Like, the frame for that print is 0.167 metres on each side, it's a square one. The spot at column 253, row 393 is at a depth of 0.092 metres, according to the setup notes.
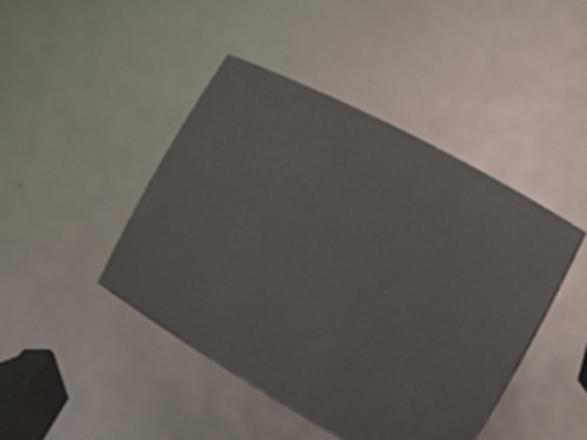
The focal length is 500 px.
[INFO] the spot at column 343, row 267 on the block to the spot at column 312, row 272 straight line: 0.003 metres
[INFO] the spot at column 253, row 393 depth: 0.092 metres
